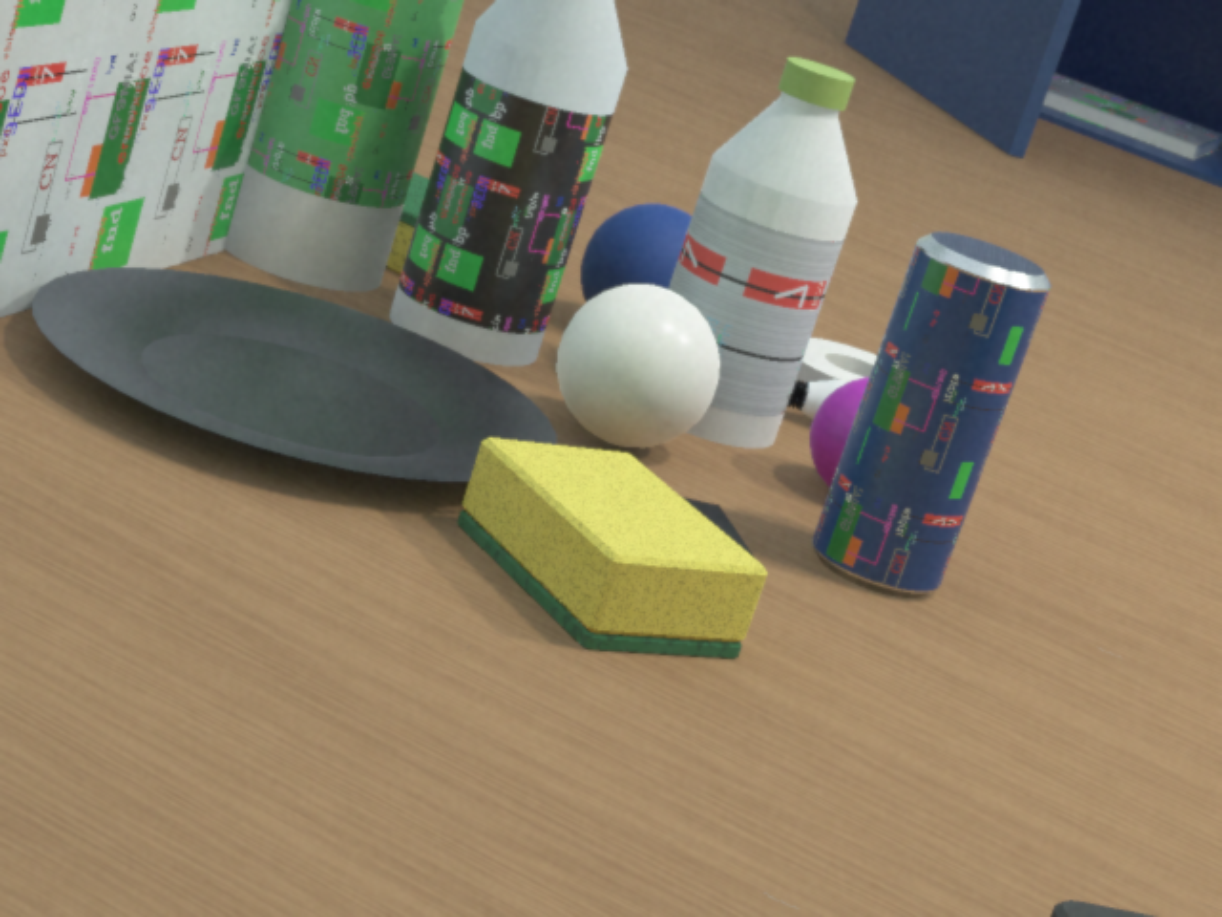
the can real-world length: 5.4 in
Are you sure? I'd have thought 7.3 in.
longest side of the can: 5.4 in
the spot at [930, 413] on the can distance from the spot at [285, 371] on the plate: 9.9 in
